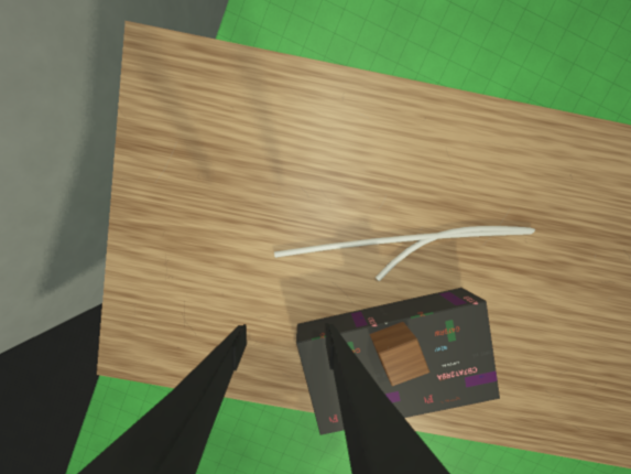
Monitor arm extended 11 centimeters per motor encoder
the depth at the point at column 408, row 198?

21.7 centimeters or so.

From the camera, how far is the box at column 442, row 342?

Estimated at 20.1 centimeters.

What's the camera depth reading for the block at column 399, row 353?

It's 17.3 centimeters away.

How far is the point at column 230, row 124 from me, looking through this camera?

It's 20.3 centimeters away.

